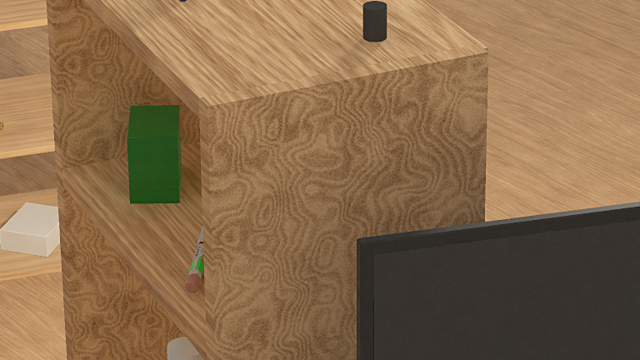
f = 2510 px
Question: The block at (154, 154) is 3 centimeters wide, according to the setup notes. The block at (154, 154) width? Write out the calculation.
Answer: Real size ≈ 3.0 cm (as stated)
There's nothing to calculate: the width is 3.0 cm.
